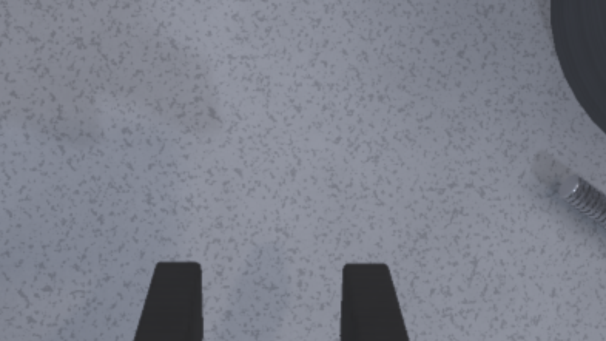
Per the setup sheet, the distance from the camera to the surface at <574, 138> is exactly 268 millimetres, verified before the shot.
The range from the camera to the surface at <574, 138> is 268 millimetres.
